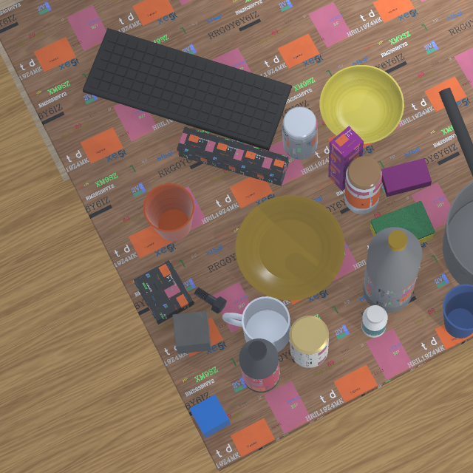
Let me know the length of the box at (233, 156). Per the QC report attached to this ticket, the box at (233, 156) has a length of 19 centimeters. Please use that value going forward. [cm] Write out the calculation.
Physical size ≈ 19.0 cm (from the question)
Answer: 19.0 cm
